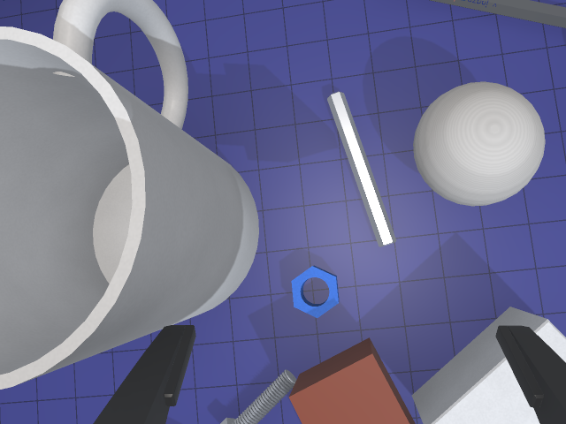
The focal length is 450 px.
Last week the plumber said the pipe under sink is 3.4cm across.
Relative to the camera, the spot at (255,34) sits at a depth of 21.9cm.
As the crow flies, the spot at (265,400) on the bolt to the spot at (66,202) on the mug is 11.9cm.
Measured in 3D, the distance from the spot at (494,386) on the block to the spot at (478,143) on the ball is 8.4cm.
